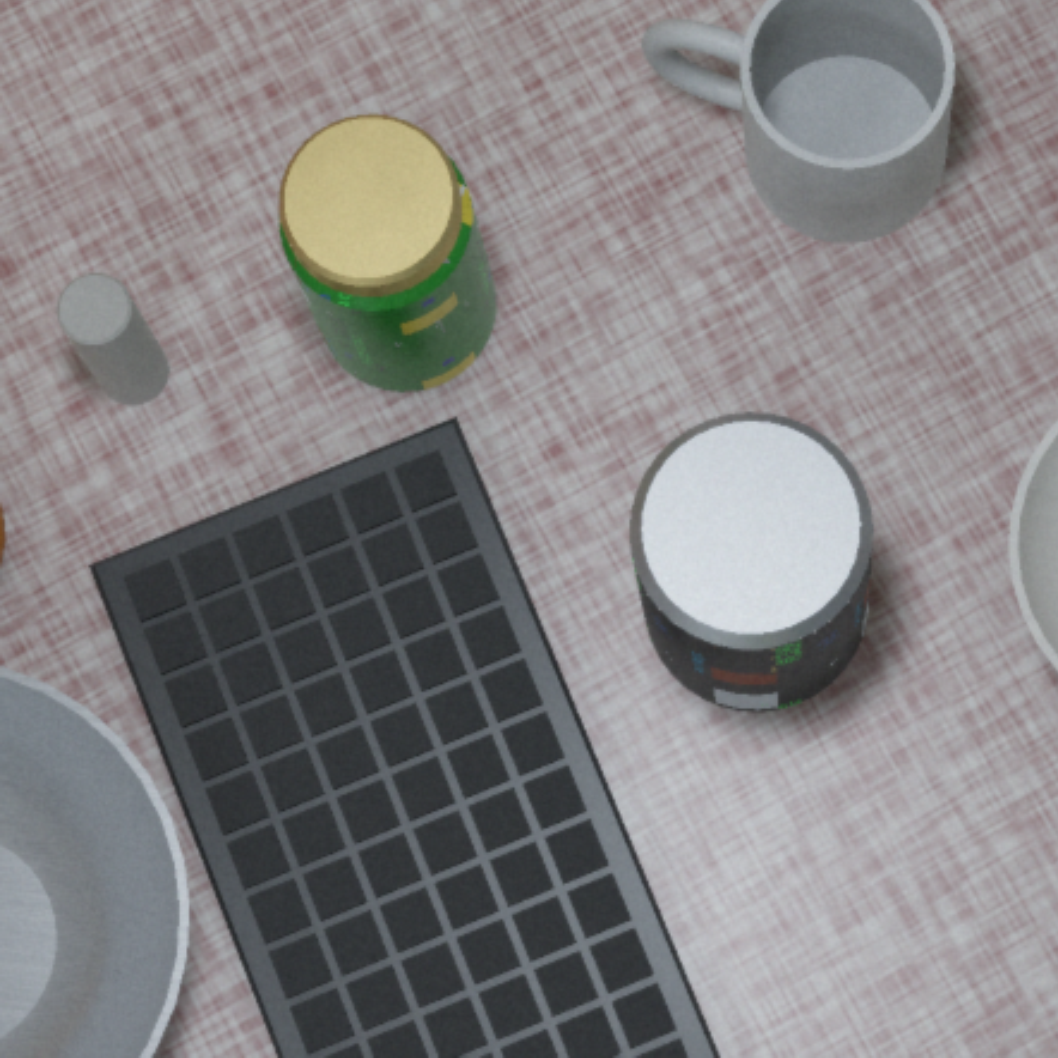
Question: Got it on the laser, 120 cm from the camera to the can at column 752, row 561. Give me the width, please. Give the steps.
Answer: Depth = 120.0 cm (given)
Opposite edges: (633, 562), (870, 562)
Span in pixels = 870 - 633 = 237 px
Focal length: about 3840 px
Real span = depth * span in pixels / focal length = 120.0 * 237 / 3840 = 7.4 cm
